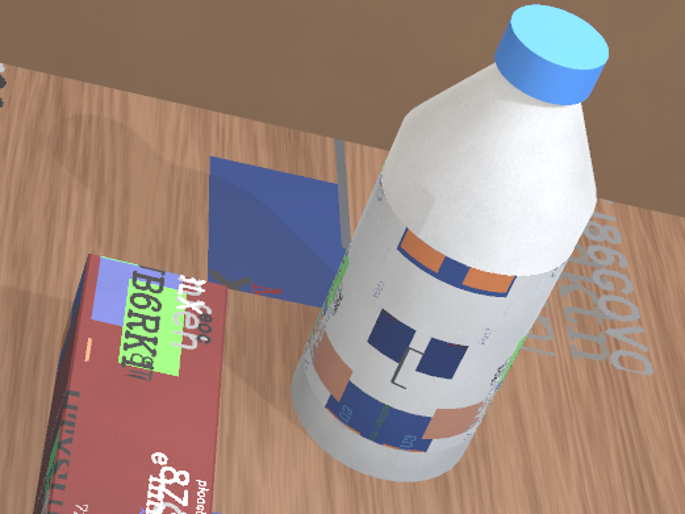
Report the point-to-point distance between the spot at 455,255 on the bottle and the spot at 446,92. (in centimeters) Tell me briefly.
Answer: Around 5 cm, point to point.
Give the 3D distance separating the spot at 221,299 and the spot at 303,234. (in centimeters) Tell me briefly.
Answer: 10.8 cm or so.
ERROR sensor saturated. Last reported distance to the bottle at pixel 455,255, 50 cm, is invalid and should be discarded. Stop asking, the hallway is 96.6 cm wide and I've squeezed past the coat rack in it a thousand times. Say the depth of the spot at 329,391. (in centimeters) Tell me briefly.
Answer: The depth is 58.9 cm.
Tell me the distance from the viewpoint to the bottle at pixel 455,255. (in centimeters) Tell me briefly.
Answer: Around 53.7 cm.
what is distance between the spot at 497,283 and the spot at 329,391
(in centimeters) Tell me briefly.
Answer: Around 7.7 cm.
